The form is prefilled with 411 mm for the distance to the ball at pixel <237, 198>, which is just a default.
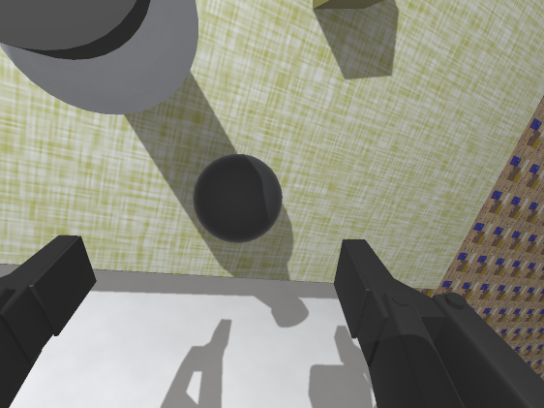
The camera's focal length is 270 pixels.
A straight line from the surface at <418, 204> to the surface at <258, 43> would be 250 mm long.
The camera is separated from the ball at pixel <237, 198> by 171 mm.
